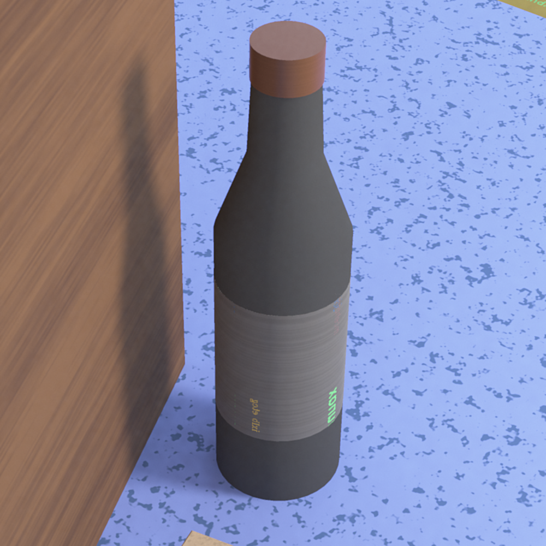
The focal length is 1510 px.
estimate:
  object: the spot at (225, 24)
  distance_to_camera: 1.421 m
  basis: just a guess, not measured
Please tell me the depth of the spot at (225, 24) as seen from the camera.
1.052 m
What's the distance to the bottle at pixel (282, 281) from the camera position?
0.627 m
